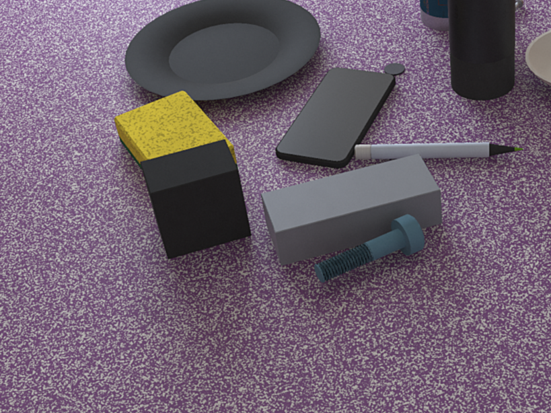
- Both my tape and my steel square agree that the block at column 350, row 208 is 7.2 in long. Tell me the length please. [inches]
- 7.2 in
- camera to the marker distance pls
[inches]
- About 49.3 in
